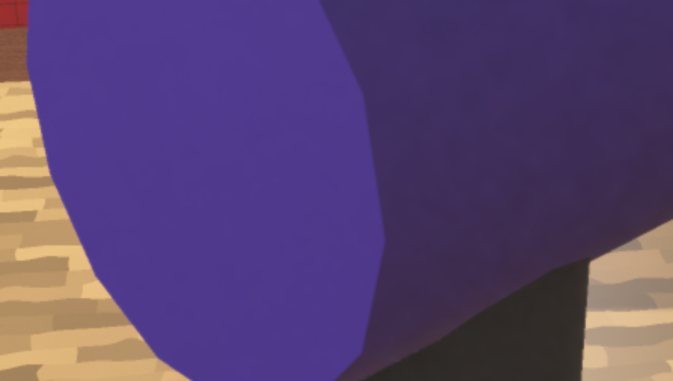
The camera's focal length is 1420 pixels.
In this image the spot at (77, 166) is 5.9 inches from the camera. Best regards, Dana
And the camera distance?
5.9 inches

